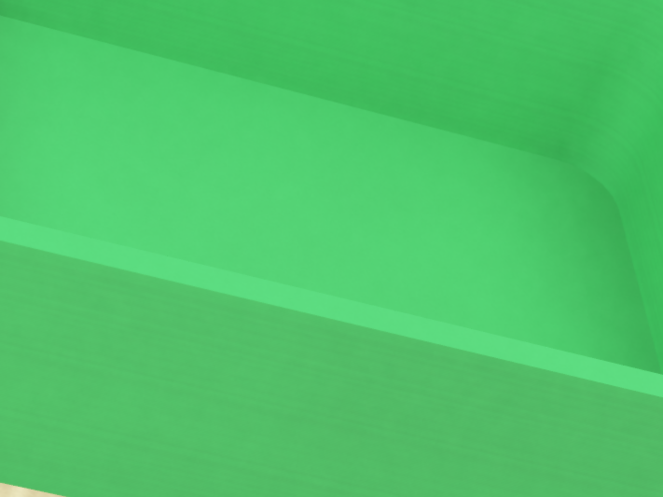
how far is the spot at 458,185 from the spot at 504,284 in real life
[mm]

It comes to 29mm.

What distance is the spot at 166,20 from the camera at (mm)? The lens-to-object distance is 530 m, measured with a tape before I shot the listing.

It looks closer to 526mm, so I'd double-check that 530 m.

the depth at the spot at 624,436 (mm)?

About 431mm.

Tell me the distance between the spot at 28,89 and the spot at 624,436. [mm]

The distance is about 138mm.

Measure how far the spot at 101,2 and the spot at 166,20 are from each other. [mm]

Roughly 13mm.

